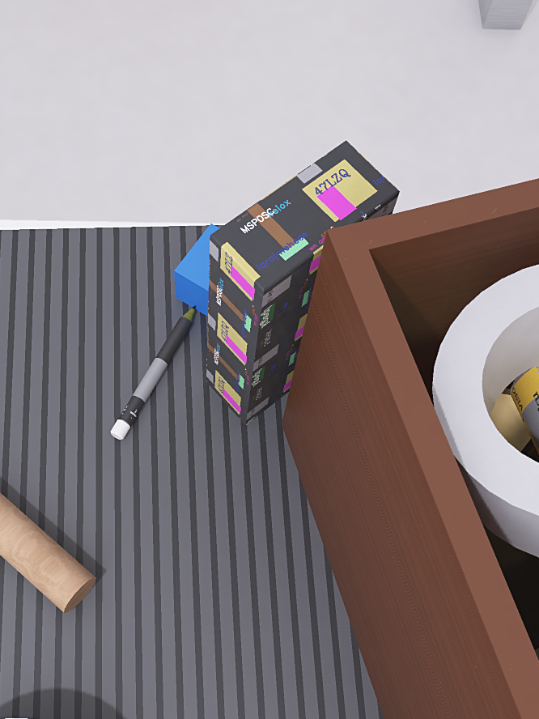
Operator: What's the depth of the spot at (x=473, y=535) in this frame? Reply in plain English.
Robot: Roughly 33 centimeters.
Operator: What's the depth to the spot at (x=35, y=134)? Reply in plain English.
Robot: Depth: 162.1 centimeters.
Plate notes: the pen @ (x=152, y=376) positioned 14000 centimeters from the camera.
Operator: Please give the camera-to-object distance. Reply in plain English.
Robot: It looks closer to 57.5 centimeters, so I'd double-check that 14000 centimeters.
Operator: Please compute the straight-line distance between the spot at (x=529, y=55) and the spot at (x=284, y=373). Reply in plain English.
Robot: ~143.1 centimeters
